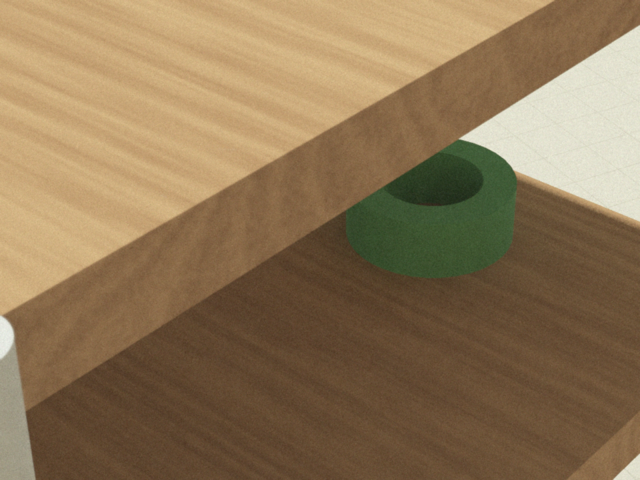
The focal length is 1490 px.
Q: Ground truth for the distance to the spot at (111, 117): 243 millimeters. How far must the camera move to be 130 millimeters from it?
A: That would be 113 millimeters.
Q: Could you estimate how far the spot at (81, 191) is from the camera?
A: 224 millimeters.
